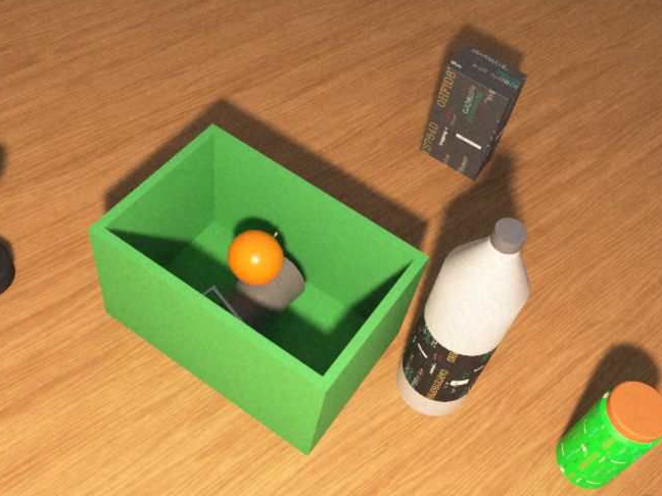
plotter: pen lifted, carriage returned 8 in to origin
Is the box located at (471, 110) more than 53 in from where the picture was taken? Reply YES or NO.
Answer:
NO.
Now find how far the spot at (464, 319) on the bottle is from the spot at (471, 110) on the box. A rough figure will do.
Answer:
16 in.
